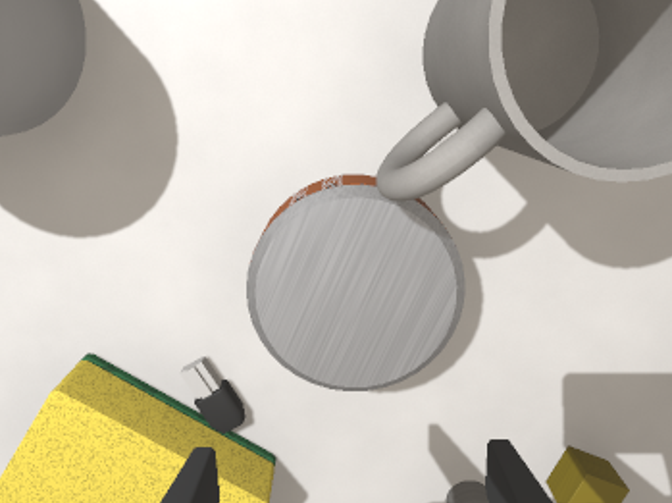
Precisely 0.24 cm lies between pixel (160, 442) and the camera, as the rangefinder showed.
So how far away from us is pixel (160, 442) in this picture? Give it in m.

0.24 cm can't be right. It looks like about 0.24 m.

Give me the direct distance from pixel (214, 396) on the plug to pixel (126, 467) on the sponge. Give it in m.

Roughly 0.045 m.

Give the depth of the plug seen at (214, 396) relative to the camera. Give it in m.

The camera is 0.258 m from the plug seen at (214, 396).

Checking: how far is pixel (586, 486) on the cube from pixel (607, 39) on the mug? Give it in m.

My estimate is 0.191 m.

